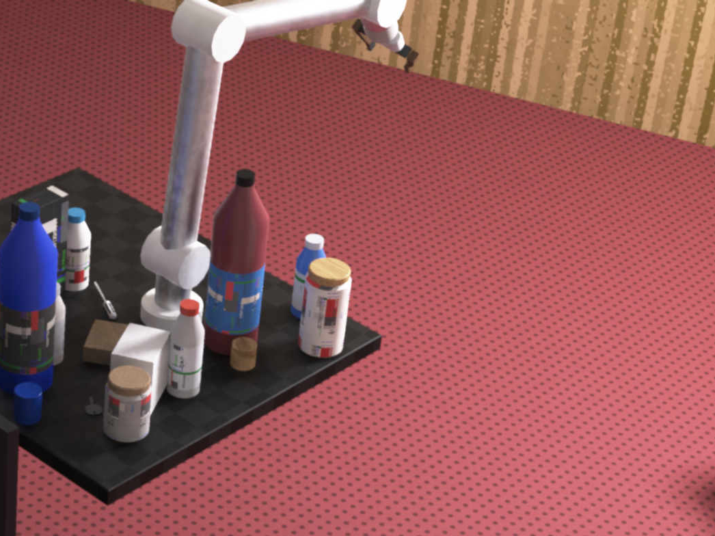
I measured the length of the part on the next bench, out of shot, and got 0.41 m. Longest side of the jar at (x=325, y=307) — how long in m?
My estimate is 0.16 m.
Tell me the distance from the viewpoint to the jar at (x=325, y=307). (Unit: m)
3.23 m from the camera.
